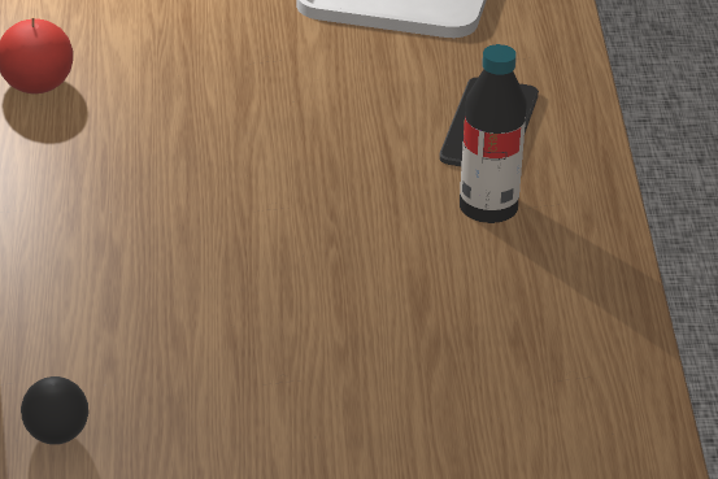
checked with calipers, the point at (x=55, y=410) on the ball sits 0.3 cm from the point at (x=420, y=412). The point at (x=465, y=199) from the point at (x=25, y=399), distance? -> Close to 0.5m.
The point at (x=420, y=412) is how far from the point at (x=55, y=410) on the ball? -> Roughly 0.3m. The 0.3 cm figure must have the wrong number or unit.
